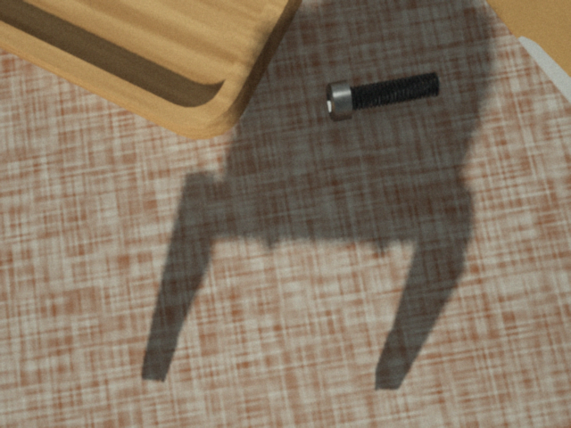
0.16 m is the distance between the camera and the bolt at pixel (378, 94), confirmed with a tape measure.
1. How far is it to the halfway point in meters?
0.08
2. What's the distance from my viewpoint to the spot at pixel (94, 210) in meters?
0.169
